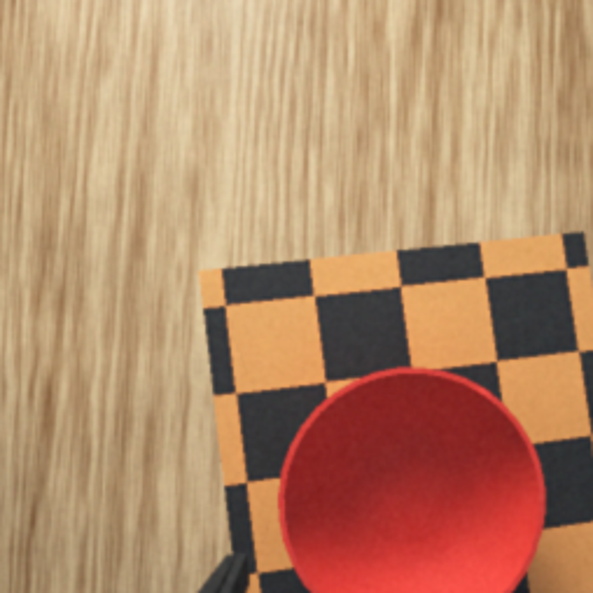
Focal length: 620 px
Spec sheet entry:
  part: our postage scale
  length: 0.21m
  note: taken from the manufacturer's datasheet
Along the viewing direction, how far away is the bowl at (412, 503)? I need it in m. 0.337
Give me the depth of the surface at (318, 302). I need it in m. 0.375
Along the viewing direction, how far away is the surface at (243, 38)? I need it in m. 0.42
